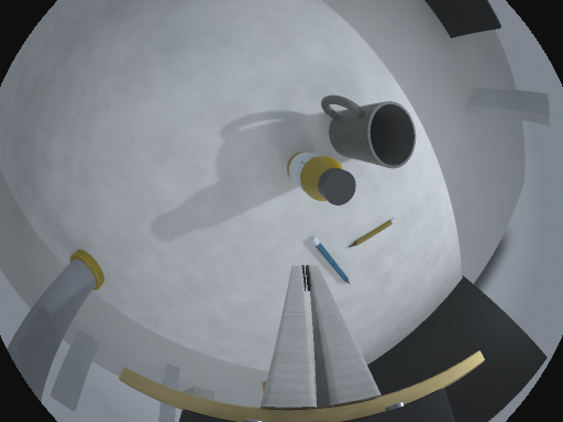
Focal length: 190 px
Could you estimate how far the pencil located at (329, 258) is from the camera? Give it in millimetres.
Along the camera's viewing axis, the pencil located at (329, 258) is 303 mm out.
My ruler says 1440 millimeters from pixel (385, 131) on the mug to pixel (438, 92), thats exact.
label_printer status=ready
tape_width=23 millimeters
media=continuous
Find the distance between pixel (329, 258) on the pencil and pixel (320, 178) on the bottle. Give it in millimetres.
The distance from pixel (329, 258) on the pencil to pixel (320, 178) on the bottle is 187 mm.
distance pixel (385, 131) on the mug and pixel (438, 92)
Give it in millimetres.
Going straight from pixel (385, 131) on the mug to pixel (438, 92) covers 1440 mm.
